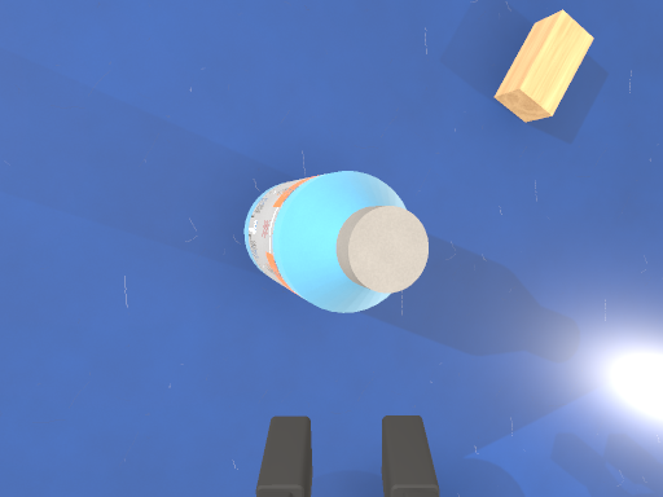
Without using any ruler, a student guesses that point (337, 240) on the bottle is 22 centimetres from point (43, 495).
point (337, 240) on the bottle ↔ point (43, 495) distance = 22.1 centimetres.
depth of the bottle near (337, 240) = 18.8 centimetres.
